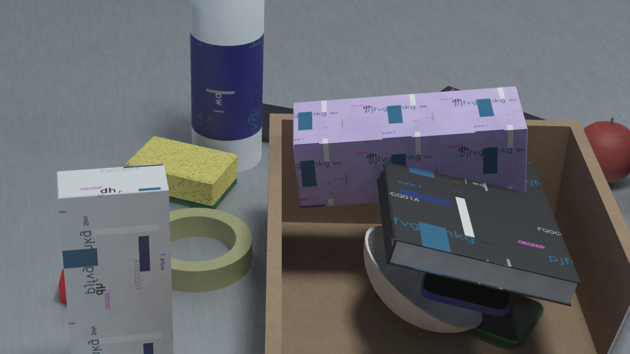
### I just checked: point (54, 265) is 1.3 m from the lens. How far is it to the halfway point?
0.65 m

